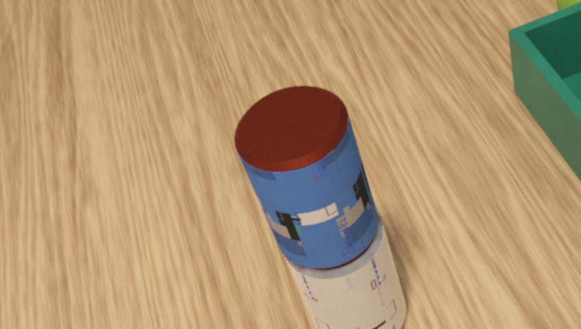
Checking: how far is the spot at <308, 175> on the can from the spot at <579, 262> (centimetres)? 27.1
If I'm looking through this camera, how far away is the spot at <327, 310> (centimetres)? 64.3
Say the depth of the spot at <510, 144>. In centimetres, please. 79
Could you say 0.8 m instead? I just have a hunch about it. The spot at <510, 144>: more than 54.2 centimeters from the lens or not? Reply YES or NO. YES
